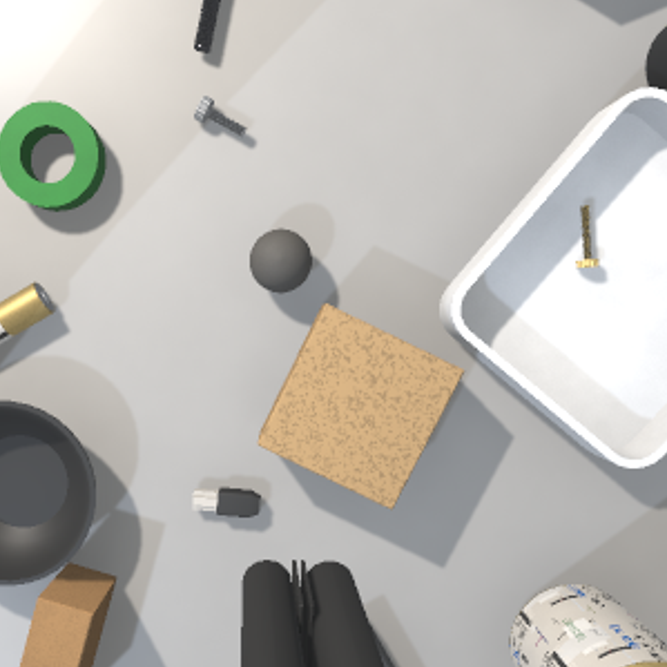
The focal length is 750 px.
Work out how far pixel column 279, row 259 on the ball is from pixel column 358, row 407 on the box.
The distance is about 9.1 cm.
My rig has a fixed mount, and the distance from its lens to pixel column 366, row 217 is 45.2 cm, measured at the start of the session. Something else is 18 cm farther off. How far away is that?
That would be 63.2 cm.
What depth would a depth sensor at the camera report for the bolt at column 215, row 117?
43.6 cm from the camera.
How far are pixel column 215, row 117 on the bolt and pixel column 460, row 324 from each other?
Straight line: 18.2 cm.
